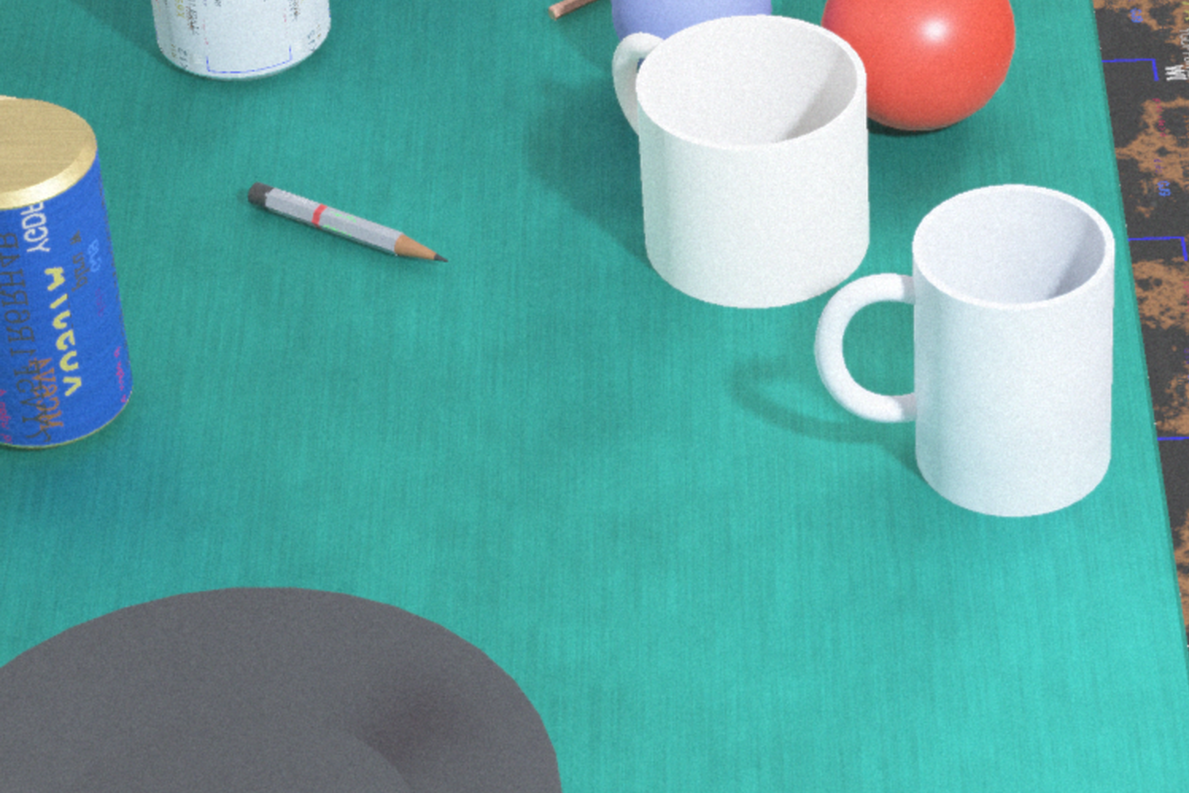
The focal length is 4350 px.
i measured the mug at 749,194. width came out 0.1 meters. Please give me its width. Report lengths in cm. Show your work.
Real size ~ 10.0 cm (from the question)
No estimate is needed, so the answer is 10.0 cm.
